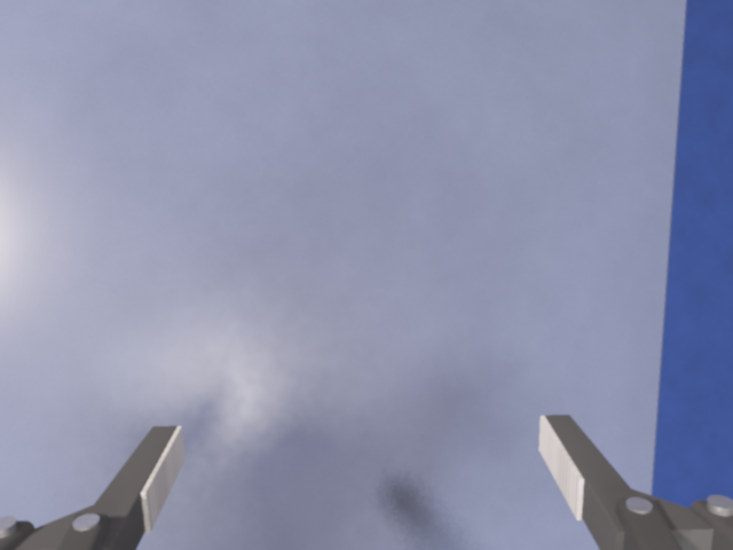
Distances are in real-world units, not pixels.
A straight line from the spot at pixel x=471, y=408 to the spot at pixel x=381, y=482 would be 5 centimeters long.
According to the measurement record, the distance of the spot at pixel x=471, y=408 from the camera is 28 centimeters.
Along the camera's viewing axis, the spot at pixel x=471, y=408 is 28 centimeters out.
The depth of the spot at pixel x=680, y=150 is 137 centimeters.
